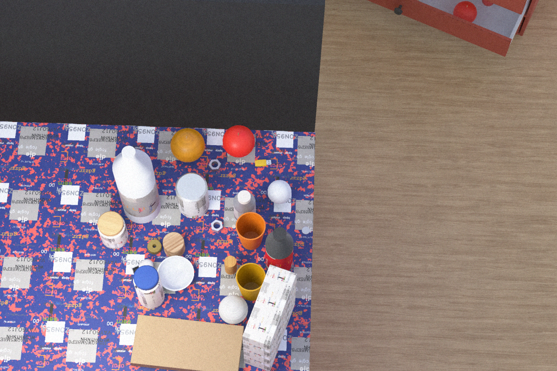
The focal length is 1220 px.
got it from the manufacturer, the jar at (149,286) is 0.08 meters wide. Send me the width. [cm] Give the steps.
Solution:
Real span = 8.0 cm (from the question)
Answer: 8.0 cm
